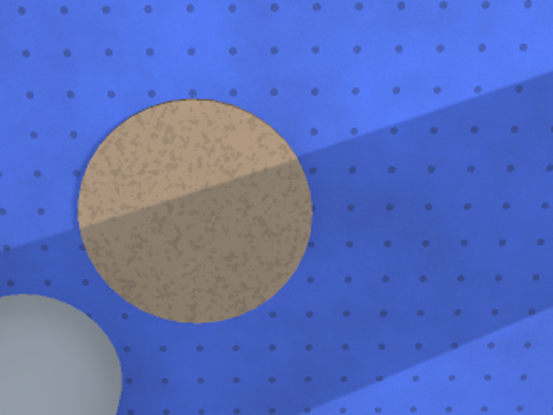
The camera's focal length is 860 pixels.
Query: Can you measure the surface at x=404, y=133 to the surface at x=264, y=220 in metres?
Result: 0.07
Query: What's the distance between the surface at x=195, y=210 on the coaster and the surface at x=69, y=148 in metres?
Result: 0.06
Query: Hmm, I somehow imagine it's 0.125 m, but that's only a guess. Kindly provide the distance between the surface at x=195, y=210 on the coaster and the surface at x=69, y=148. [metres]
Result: 0.06
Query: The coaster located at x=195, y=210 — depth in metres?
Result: 0.369
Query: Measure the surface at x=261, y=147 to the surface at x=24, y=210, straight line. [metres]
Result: 0.107
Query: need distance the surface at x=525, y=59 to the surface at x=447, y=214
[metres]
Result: 0.071
